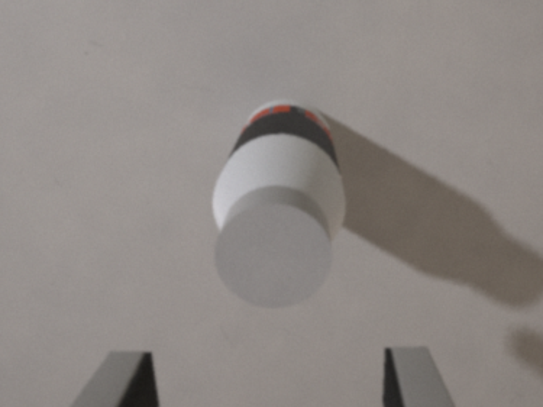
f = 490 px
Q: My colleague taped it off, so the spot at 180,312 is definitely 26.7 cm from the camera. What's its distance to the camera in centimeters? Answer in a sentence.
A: Measured from the camera, the spot at 180,312 is 26.7 cm away.
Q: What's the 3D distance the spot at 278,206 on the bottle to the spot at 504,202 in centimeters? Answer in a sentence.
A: A string stretched from the spot at 278,206 on the bottle to the spot at 504,202 would measure 16 cm.
